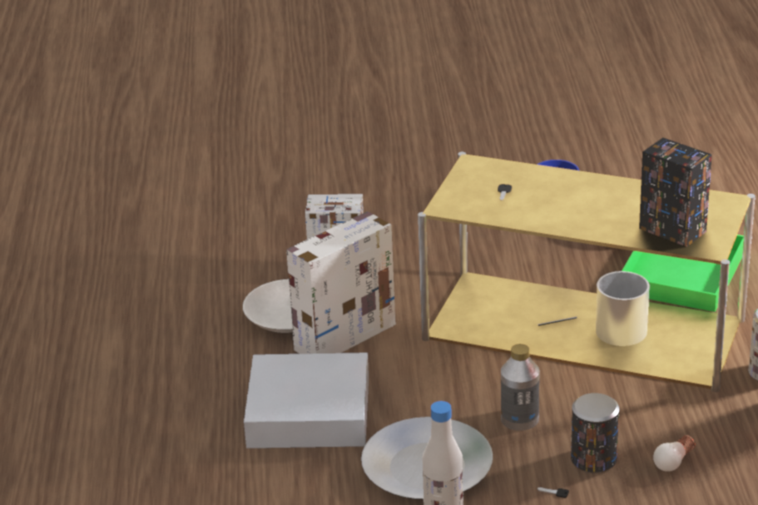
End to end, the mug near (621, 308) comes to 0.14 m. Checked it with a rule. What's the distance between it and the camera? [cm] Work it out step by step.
Actual size = 14.0 cm, as given
Edge pixels: (621, 345), (623, 271)
Apparent size = sqrt((623 - 621)^2 + (345 - 271)^2) = 74 px
Focal length ≈ 1890 px
Distance = focal length * actual size / apparent size = 1890 * 14.0 / 74 = 357.6 cm
